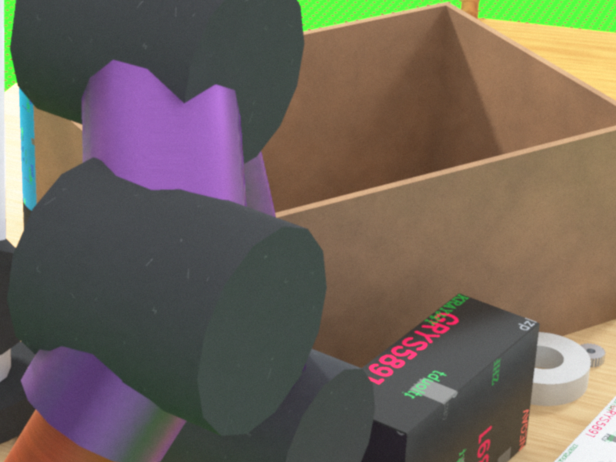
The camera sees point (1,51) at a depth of 1229mm.
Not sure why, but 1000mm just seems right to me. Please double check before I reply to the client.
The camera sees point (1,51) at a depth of 1229mm.
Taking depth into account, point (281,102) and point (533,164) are 455mm apart.
